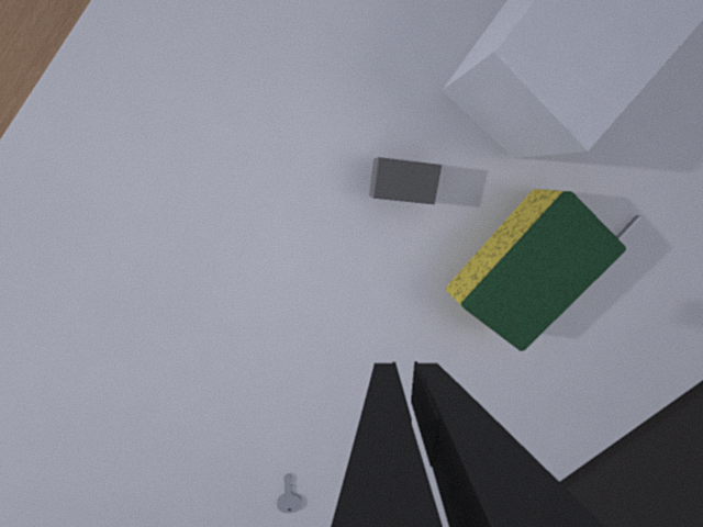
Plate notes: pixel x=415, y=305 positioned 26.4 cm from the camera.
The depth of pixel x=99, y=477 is 29.5 cm.
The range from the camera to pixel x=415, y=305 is 26.4 cm.
